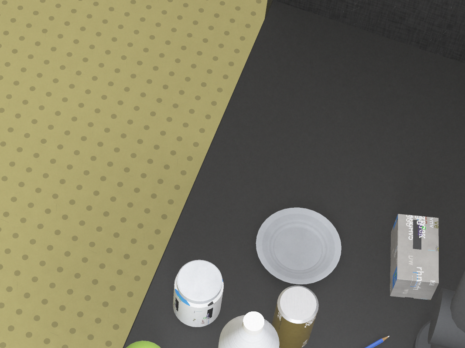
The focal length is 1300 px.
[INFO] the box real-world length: 0.14 meters
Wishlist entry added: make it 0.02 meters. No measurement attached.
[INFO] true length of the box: 0.14 meters
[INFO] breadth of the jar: 0.08 meters
